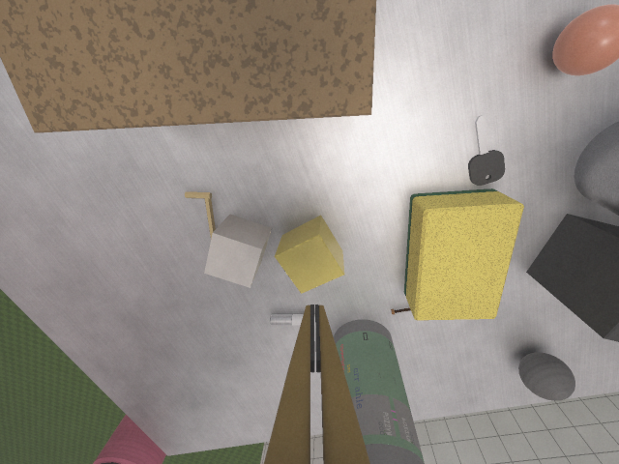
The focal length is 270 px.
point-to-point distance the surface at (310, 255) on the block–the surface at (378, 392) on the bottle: 11.2 centimeters
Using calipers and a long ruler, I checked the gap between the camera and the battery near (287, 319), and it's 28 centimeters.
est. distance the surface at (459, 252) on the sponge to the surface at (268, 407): 31.6 centimeters
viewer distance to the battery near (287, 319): 28 centimeters
